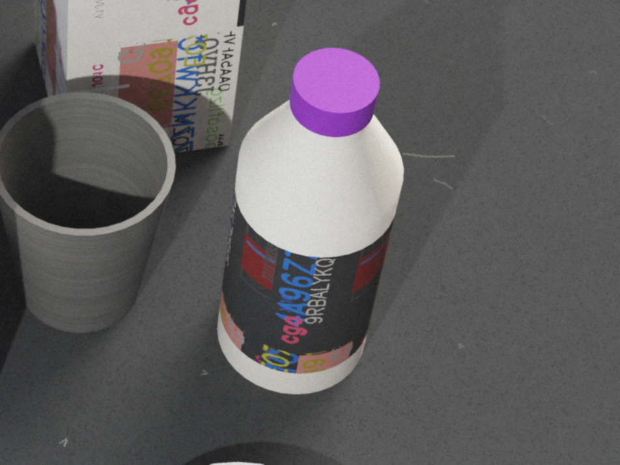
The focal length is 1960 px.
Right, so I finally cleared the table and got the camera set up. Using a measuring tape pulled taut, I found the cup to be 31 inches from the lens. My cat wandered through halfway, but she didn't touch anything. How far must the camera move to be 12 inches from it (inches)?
19

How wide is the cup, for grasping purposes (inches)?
2.5

